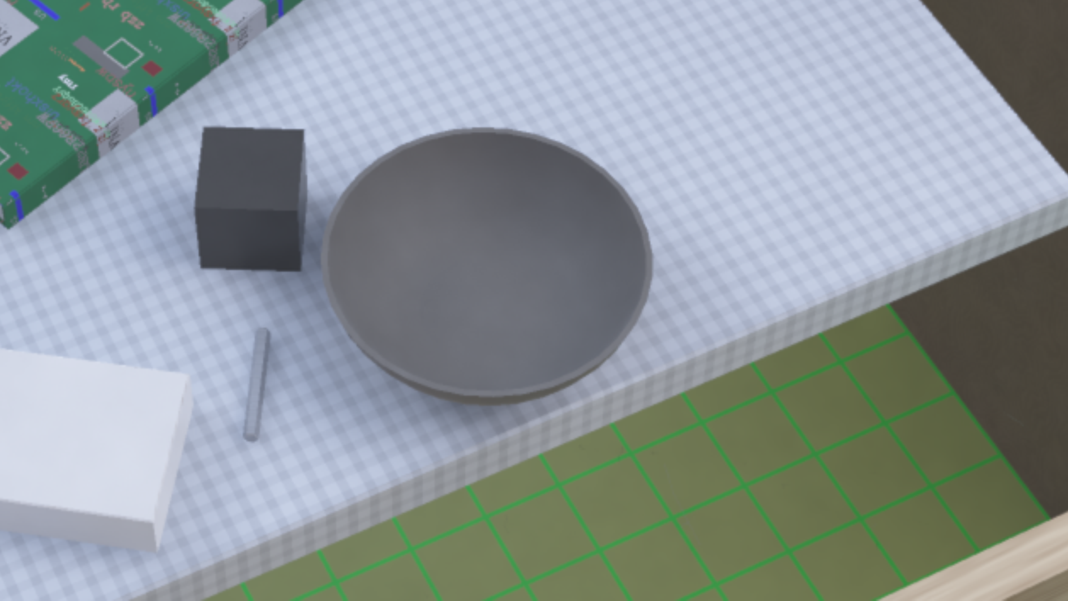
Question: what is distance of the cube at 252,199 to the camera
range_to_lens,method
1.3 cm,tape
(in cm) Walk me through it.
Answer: 1.3 cm can't be right, so I'll go by the picture.
True size: about 5.1 cm
Endpoints: (196, 197), (306, 200)
Apparent size = sqrt((306 - 196)^2 + (200 - 197)^2) = 110 px
Focal length: about 2730 px
Distance from the camera = focal length * true size / apparent size = 2730 * 5.1 / 110 = 126.6 cm
